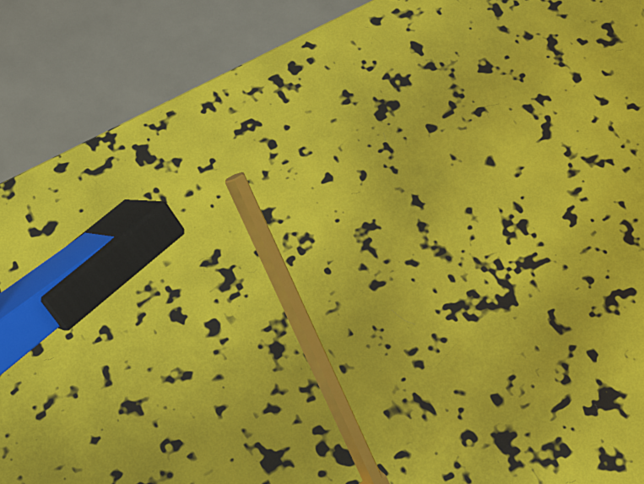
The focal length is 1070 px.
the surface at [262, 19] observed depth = 156.9cm
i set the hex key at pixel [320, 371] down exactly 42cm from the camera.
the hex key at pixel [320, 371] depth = 42cm
